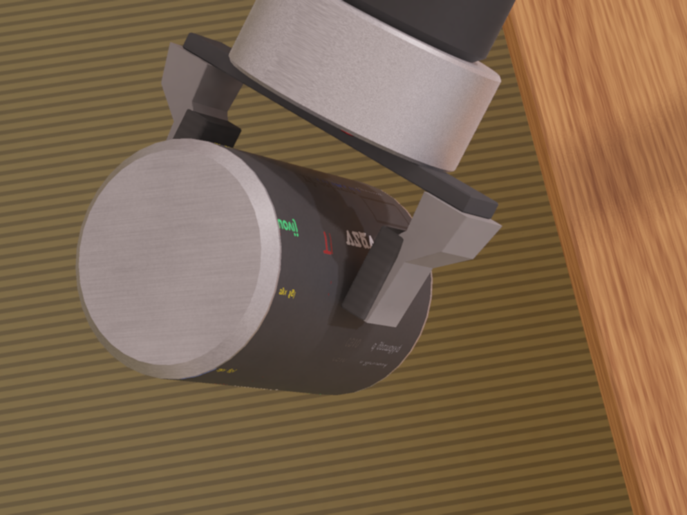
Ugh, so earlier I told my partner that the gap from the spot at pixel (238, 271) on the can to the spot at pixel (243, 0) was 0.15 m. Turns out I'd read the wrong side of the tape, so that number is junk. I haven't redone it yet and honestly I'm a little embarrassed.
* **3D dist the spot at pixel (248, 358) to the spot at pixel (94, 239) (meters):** 0.06
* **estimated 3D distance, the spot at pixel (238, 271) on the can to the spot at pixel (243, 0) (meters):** 1.38
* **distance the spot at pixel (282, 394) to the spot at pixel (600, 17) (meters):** 0.71
